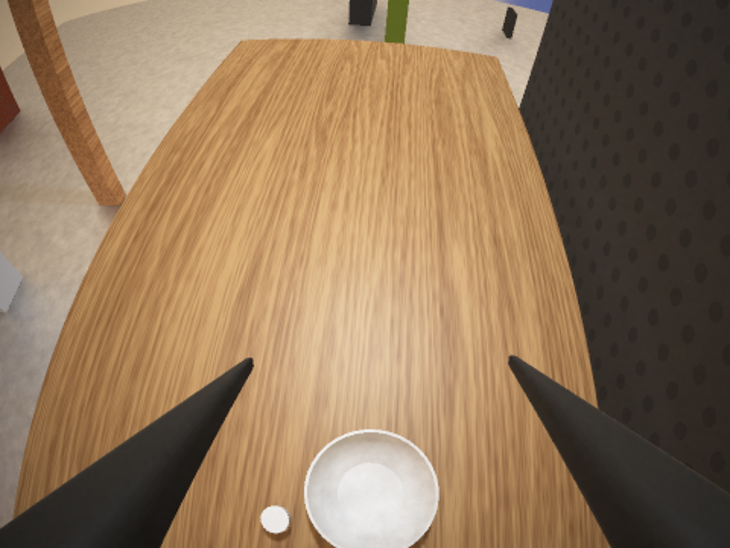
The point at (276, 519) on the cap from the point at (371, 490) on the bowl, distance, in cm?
Just about 10.7cm.
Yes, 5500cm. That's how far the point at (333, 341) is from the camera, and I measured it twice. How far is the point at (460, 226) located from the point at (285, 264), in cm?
roughly 27.3cm
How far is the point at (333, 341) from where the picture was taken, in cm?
Roughly 48.5cm. The 5500cm figure must have the wrong number or unit.
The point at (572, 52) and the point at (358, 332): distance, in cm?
Looks like 82.4cm.
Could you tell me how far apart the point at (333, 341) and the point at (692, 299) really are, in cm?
They're about 48.4cm apart.
